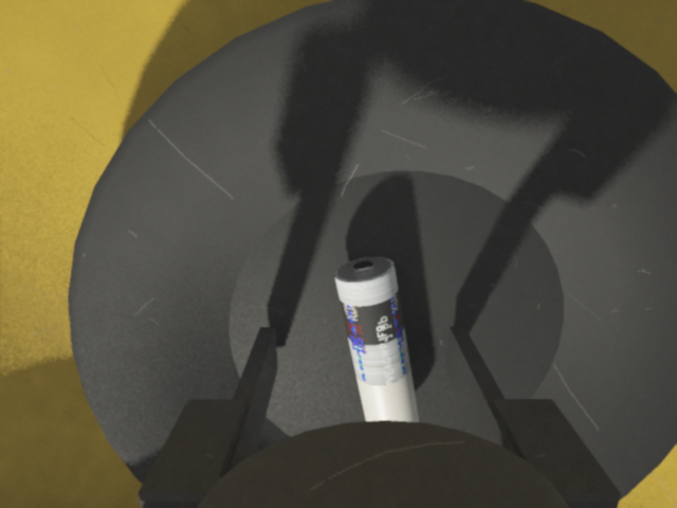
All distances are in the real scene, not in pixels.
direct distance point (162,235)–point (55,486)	15 cm
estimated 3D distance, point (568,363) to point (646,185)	8 cm
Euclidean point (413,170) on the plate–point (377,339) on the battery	6 cm
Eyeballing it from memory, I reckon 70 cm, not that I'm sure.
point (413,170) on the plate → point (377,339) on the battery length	6 cm
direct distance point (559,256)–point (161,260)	14 cm
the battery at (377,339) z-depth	14 cm
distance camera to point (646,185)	13 cm
